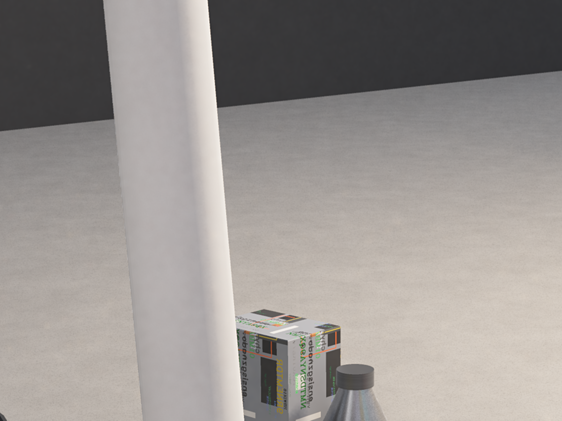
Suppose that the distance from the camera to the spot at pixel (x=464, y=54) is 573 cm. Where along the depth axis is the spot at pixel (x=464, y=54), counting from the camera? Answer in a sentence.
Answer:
The z-distance from the camera to the spot at pixel (x=464, y=54) is 573 cm.
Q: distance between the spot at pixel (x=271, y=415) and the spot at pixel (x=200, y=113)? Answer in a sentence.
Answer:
The 3D distance between the spot at pixel (x=271, y=415) and the spot at pixel (x=200, y=113) comes to 54.5 cm.
